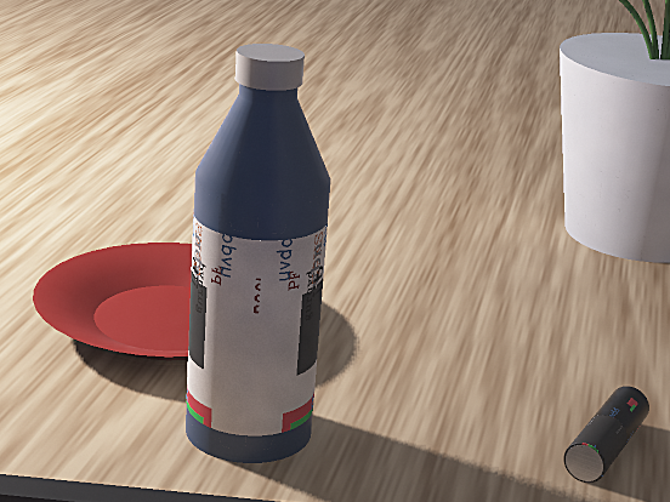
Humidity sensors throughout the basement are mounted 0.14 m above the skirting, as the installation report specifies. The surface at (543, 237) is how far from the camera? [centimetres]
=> Roughly 93.9 centimetres
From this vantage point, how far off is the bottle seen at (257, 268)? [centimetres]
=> Roughly 60.4 centimetres
